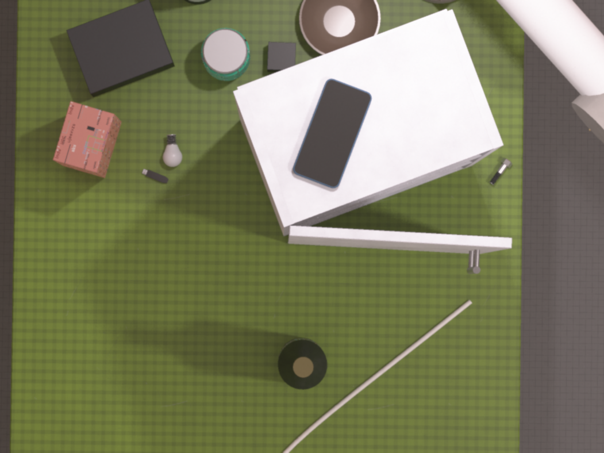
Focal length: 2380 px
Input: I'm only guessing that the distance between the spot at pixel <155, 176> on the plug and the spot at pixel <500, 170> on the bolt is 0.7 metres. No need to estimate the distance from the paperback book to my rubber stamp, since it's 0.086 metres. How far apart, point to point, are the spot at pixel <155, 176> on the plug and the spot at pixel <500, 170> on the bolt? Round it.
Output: Roughly 0.6 metres
